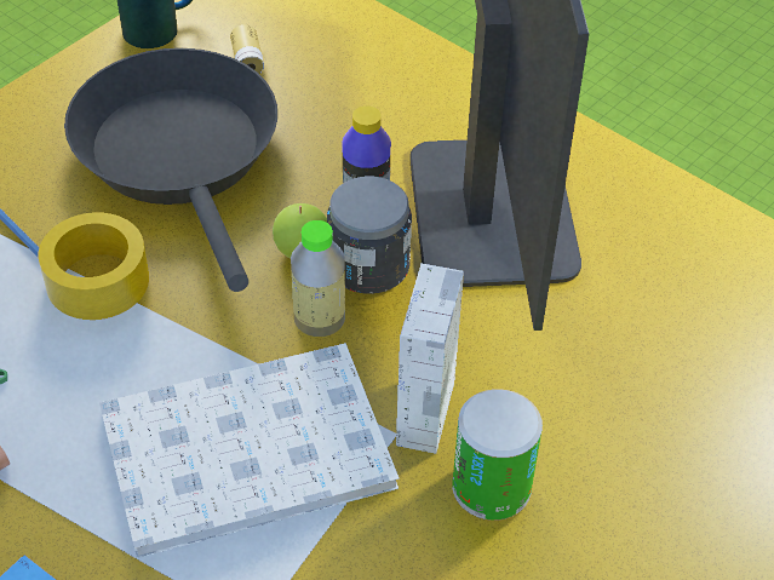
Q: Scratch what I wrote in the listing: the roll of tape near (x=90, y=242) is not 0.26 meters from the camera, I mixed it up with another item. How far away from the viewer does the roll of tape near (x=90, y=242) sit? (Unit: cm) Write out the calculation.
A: Actual size ≈ 10.3 cm
Edge pixels: (44, 278), (144, 253)
Size in pixels = sqrt((144 - 44)^2 + (278 - 253)^2) = 103 px
Focal length ≈ 1400 px
Distance from the camera = focal length * actual size / size in pixels = 1400 * 10.3 / 103 = 140.0 cm
